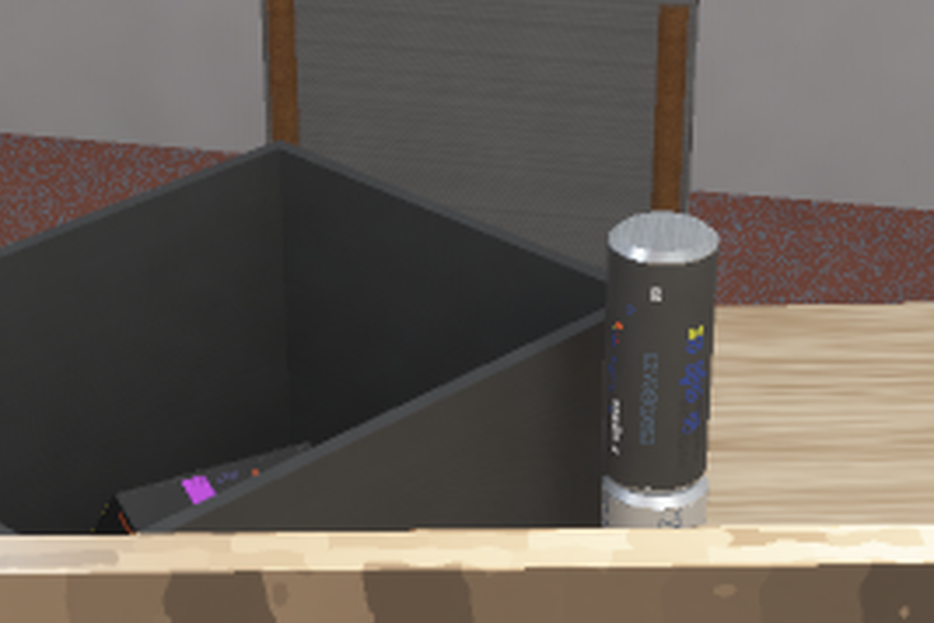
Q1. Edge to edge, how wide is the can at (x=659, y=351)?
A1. 0.05 m

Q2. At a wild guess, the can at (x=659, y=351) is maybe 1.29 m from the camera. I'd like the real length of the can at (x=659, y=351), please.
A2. 0.14 m

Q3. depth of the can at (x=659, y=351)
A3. 1.3 m

